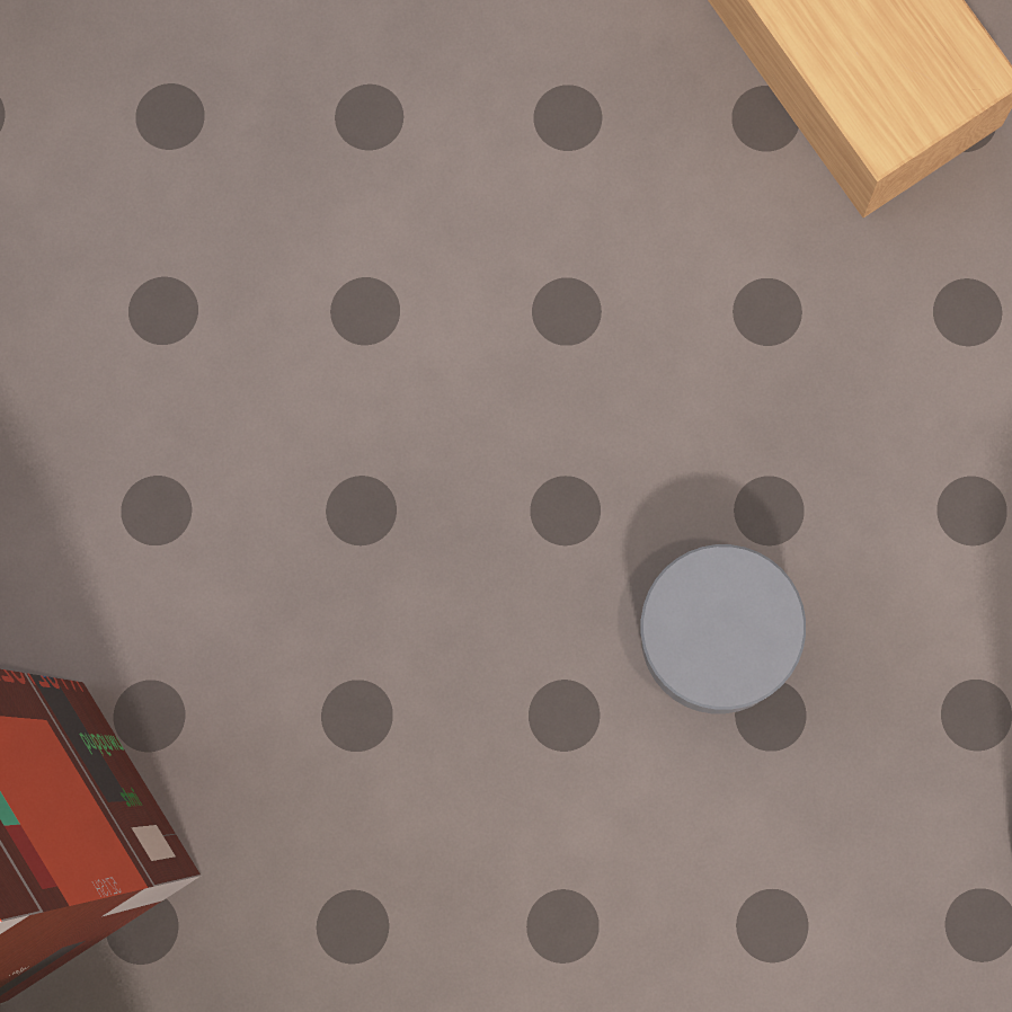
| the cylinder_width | 41 mm |
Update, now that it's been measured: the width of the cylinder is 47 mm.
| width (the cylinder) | 47 mm |
